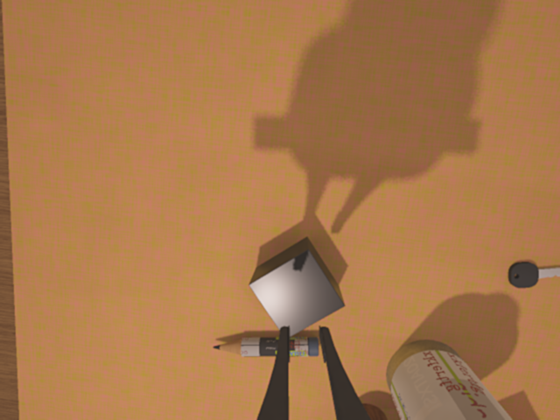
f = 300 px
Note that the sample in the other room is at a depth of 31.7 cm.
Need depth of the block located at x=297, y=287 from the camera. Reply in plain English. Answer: Along the camera's viewing axis, the block located at x=297, y=287 is 21.7 cm out.
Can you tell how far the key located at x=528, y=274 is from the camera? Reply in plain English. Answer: Measured from the camera, the key located at x=528, y=274 is 23.9 cm away.
